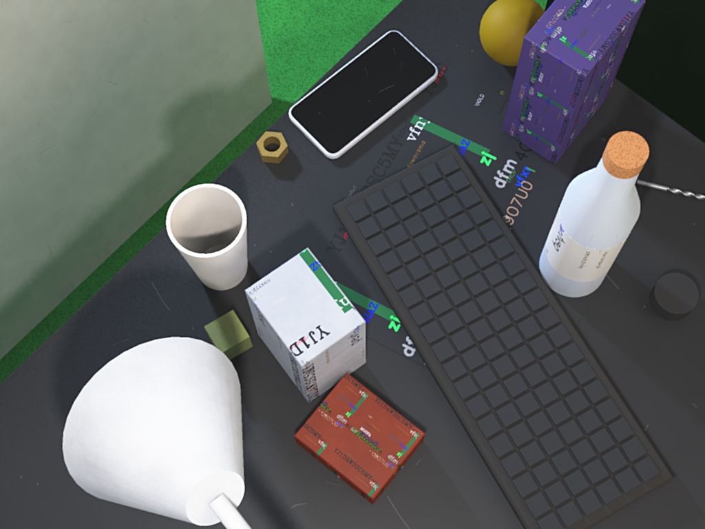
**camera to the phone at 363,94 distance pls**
1063 mm.

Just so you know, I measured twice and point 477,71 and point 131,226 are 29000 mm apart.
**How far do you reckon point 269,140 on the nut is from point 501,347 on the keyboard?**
They're about 295 mm apart.

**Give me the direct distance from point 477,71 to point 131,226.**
I think there's been a mix-up: it looks like 859 mm, not 29000 mm.

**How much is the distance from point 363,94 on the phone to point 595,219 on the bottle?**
304 mm or so.

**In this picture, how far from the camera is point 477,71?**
Roughly 1081 mm from the viewpoint.

